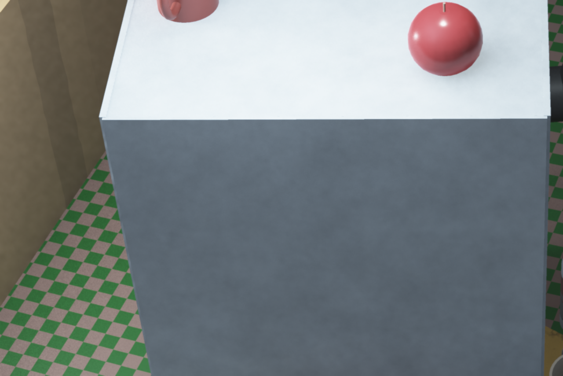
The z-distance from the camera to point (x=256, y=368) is 2 m.
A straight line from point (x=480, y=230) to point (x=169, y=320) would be 0.4 m long.
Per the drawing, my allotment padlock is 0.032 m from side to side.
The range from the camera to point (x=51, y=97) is 2.3 m.
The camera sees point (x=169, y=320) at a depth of 2 m.
